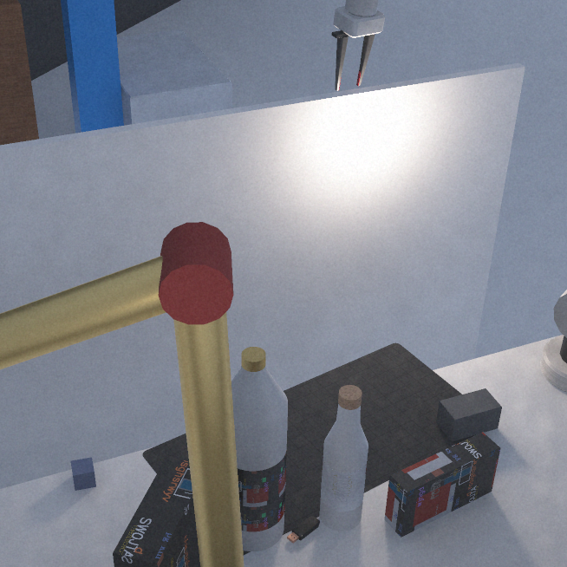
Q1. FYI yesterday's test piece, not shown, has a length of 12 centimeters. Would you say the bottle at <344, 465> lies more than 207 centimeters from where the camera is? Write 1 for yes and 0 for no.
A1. 0

